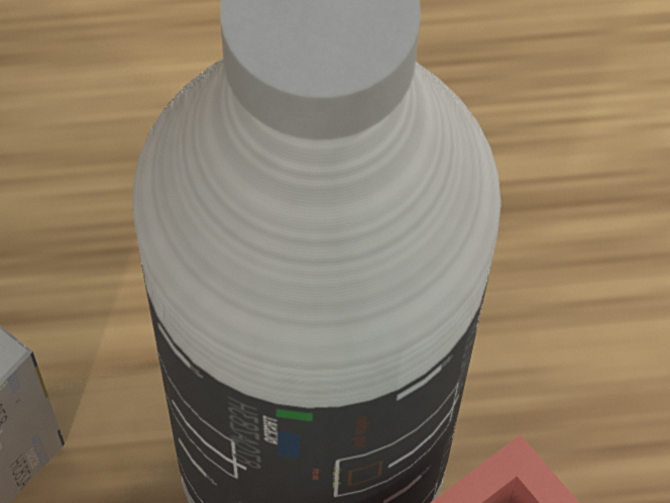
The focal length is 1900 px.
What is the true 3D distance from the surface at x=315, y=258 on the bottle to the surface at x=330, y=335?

1.7 centimeters.

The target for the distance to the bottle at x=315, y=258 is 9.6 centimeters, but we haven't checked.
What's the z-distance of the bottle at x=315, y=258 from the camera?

31.2 centimeters.

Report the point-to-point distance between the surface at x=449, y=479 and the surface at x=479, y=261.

14.4 centimeters.

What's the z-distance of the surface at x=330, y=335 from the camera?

32.3 centimeters.

